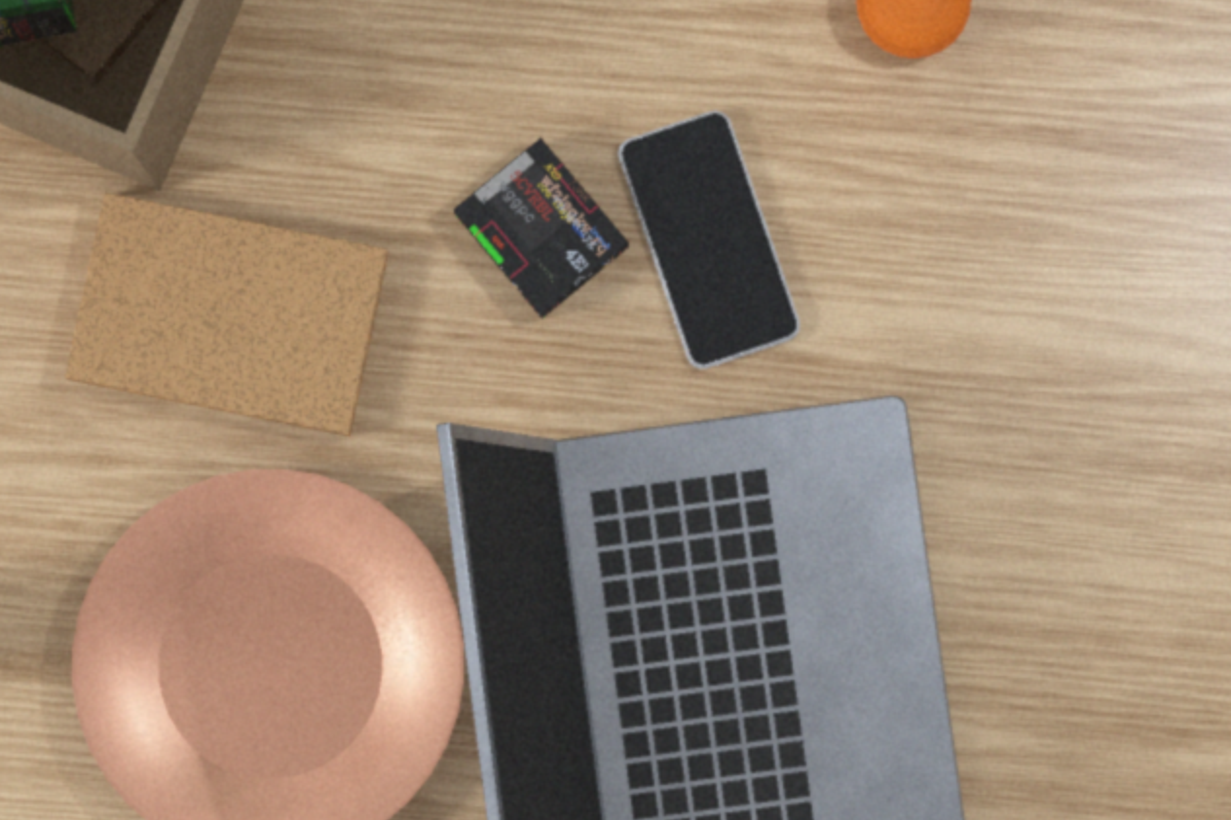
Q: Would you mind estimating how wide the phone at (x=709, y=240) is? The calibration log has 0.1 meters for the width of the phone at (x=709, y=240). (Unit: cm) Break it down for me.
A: Physical span = 10.0 cm (as stated)
No estimate is needed, so the answer is 10.0 cm.
